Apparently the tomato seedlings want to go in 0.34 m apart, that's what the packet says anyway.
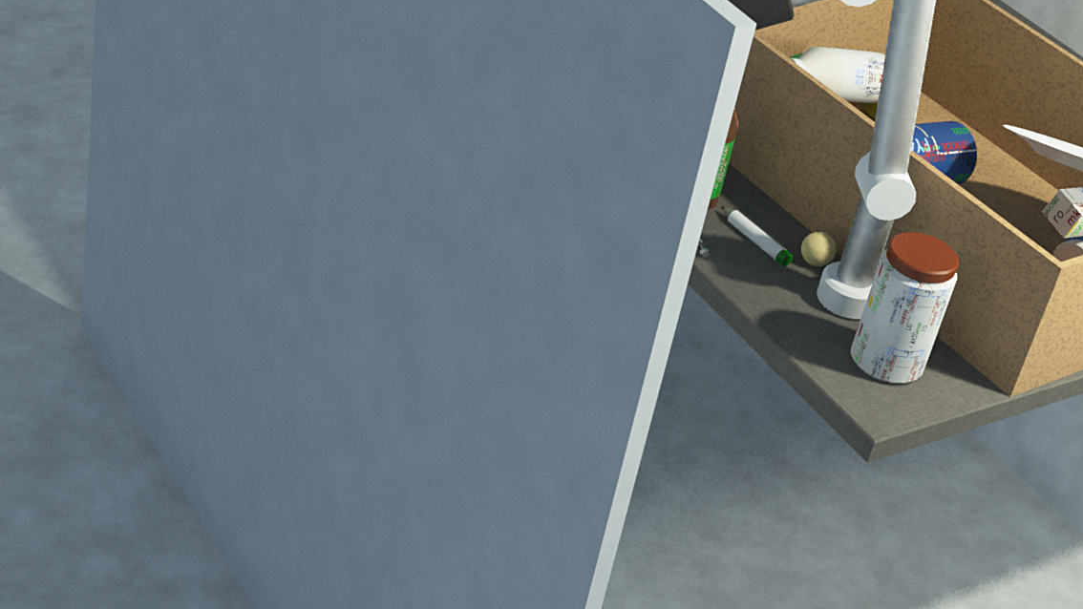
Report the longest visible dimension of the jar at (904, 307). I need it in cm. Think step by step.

Distance from the camera: about 191.7 cm
Edge pixels: (881, 379), (929, 235)
Apparent size = sqrt((929 - 881)^2 + (379 - 235)^2) = 152 px
Focal length: about 1830 px
Actual size = distance from the camera * apparent size / focal length = 191.7 * 152 / 1830 = 15.9 cm
